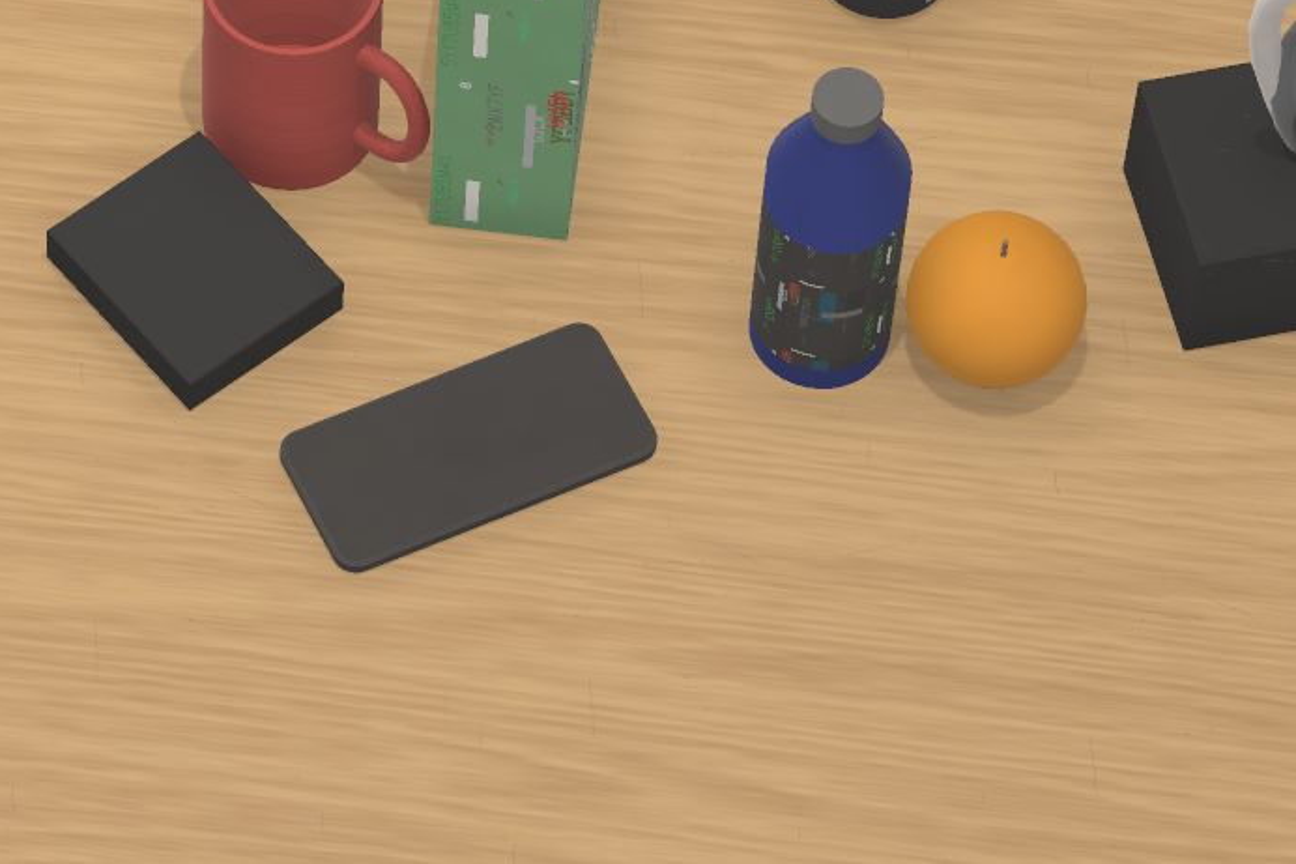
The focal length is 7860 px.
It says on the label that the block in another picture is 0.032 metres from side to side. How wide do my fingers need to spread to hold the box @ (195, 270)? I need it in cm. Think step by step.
Distance from the camera ≈ 343.0 cm
Opposite edges: (117, 186), (274, 354)
Apparent size = √((274 - 117)² + (354 - 186)²) = 230 px
Real size = distance from the camera · apparent size / focal length = 343.0 · 230 / 7860 = 10.0 cm
